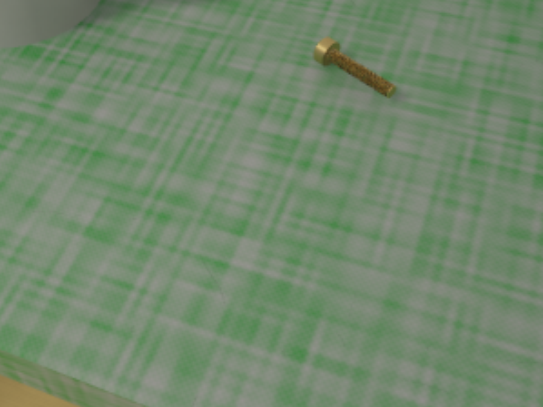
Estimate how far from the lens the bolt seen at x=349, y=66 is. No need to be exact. I'd say 31 centimetres.
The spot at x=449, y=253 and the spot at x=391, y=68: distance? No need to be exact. Just about 10 centimetres.
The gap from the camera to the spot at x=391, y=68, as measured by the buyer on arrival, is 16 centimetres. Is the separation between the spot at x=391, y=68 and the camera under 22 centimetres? yes
